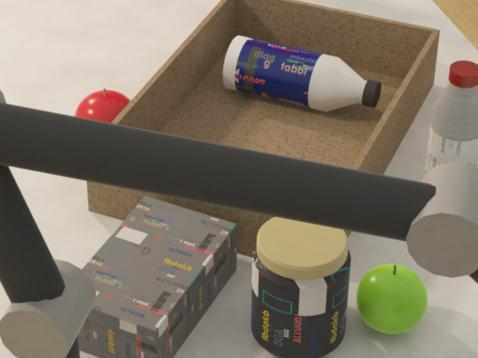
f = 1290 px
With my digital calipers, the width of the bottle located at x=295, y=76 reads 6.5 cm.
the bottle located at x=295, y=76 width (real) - 6.5 cm.
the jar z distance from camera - 115.7 cm.
